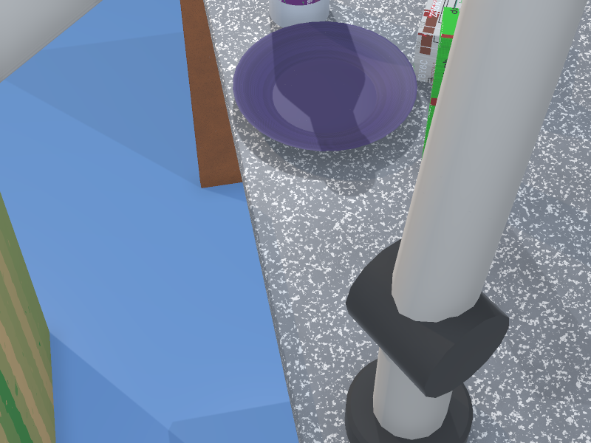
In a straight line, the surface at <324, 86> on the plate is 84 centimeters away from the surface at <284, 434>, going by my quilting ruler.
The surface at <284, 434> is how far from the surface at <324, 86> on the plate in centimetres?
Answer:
84 cm
